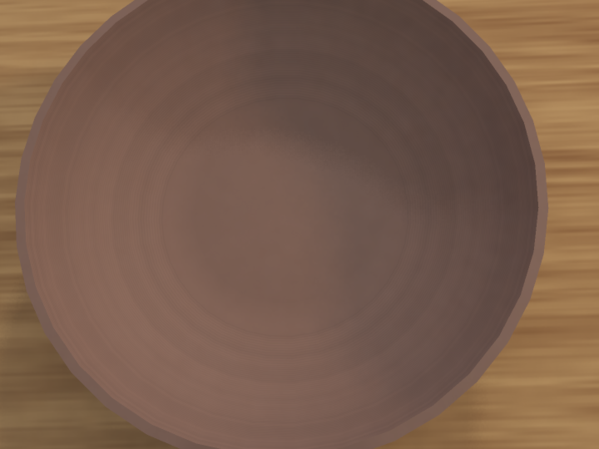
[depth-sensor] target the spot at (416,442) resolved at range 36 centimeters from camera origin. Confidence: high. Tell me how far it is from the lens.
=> 36 centimeters
